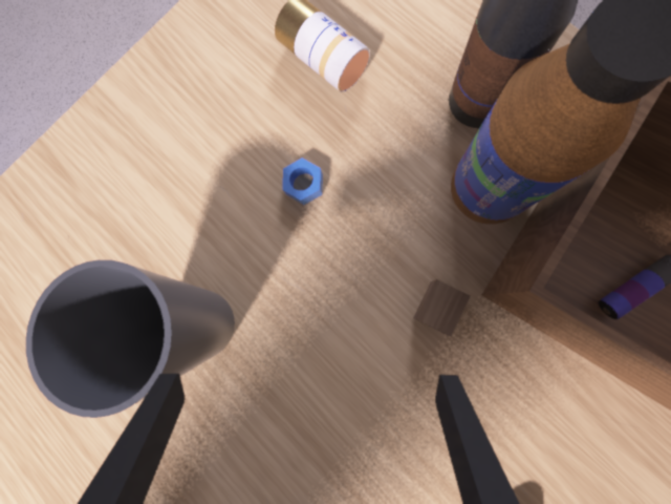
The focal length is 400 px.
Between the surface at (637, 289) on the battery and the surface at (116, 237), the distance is 34.6 cm.
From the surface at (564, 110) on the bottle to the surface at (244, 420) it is 24.9 cm.
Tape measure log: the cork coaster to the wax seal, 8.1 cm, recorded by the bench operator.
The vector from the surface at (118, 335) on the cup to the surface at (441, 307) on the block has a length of 18.8 cm.
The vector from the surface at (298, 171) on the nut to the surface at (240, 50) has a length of 11 cm.
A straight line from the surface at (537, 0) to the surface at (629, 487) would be 27.3 cm long.
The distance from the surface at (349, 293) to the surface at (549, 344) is 13.2 cm.
